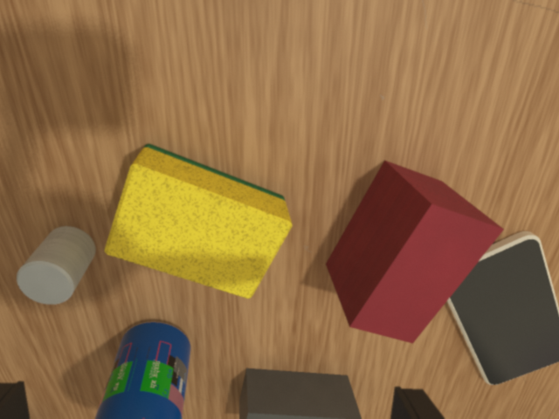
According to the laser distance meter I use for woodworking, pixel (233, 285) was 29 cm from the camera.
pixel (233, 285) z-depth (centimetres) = 29
